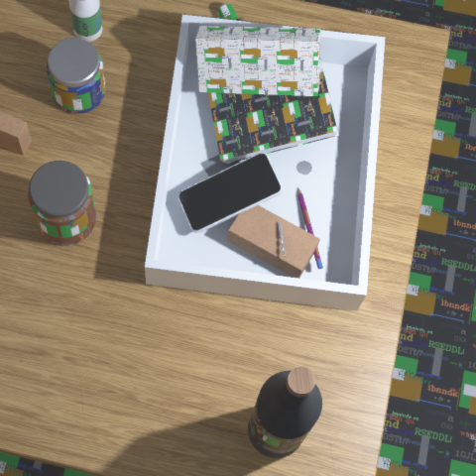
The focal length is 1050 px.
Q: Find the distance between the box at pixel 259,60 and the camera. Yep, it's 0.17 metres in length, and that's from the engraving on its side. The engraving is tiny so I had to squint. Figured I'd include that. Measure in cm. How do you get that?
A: Actual size ≈ 17.0 cm (your figure)
Edges: (197, 59), (320, 62)
Size in pixels = √((320 − 197)² + (62 − 59)²) = 123 px
Depth = focal length × actual size ÷ size in pixels = 1050 × 17.0 ÷ 123 = 145.1 cm
